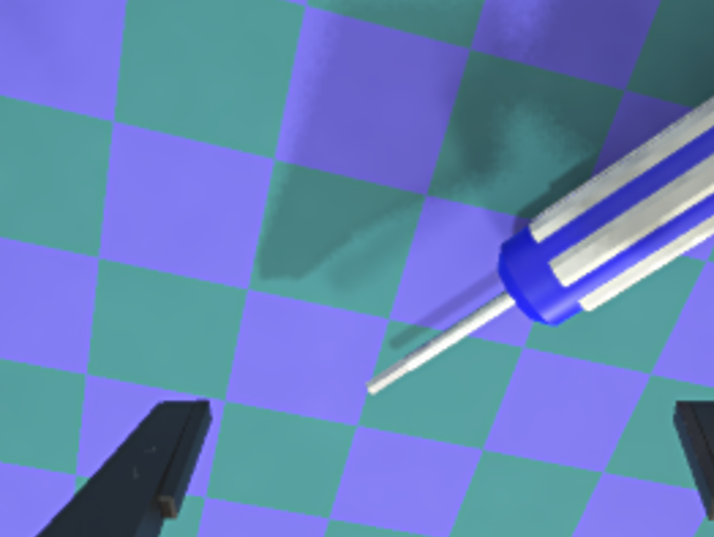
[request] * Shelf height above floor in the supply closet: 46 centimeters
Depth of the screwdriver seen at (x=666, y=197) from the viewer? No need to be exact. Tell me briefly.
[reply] Maybe 14 centimeters.
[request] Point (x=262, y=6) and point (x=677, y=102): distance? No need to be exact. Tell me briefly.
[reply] My estimate is 8 centimeters.
